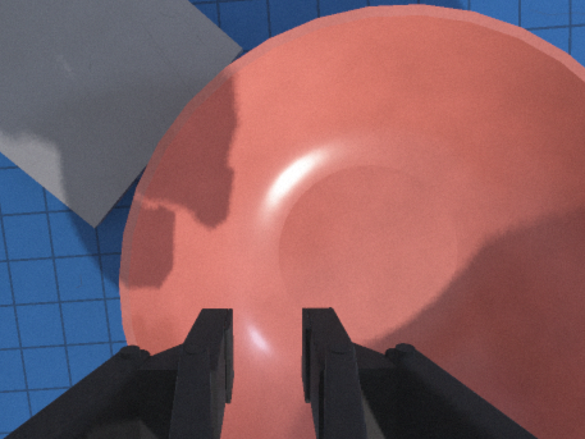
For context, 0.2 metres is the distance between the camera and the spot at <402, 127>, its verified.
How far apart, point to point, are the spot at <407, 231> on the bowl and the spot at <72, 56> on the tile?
0.147 metres
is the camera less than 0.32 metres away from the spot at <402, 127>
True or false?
True
